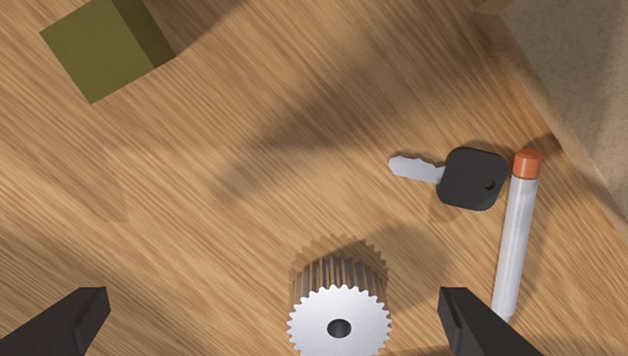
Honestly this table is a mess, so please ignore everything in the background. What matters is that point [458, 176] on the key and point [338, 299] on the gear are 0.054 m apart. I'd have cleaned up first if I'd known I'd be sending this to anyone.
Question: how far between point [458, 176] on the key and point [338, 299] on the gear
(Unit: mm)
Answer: 54

